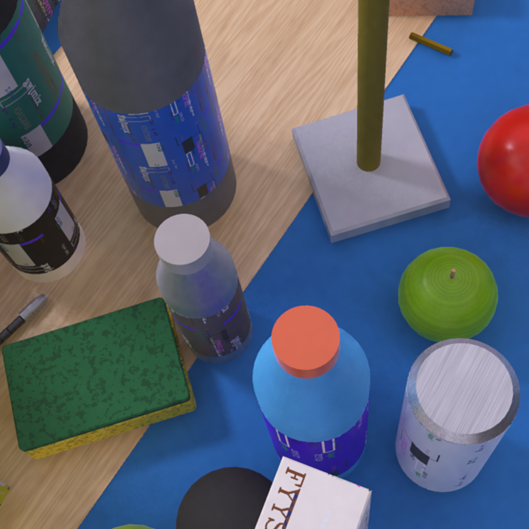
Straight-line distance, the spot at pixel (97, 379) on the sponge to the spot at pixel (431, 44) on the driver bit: 0.35 m.
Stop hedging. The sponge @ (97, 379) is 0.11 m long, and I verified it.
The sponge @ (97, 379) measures 0.07 m across.
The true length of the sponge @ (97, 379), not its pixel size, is 0.11 m.
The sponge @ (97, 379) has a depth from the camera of 0.54 m.
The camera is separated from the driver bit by 0.63 m.
